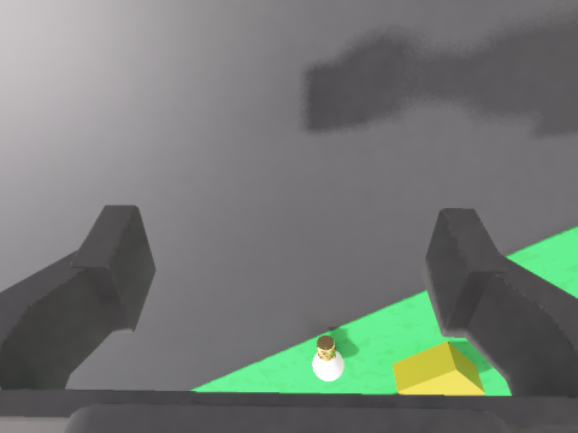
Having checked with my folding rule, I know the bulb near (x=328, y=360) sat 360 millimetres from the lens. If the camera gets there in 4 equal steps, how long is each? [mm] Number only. 90
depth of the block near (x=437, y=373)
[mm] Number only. 363
